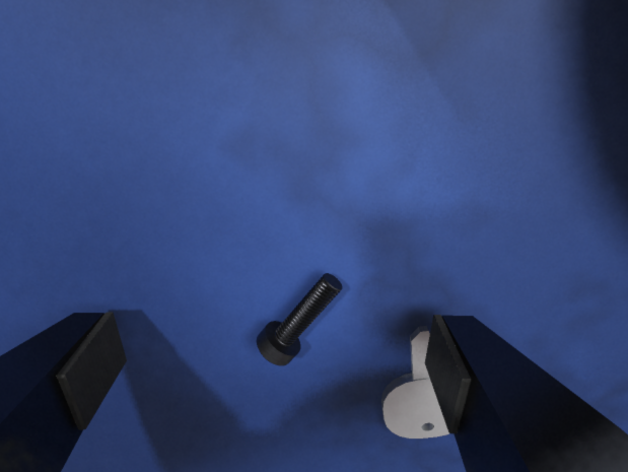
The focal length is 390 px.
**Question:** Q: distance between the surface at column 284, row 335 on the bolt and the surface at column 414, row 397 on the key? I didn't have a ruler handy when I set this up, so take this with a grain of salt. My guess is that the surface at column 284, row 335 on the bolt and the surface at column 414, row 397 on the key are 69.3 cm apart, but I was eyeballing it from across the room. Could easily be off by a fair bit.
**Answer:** 4.8 cm

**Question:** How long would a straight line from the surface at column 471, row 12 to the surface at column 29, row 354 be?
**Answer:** 11.1 cm

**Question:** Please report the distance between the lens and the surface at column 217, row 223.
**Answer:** 9.4 cm

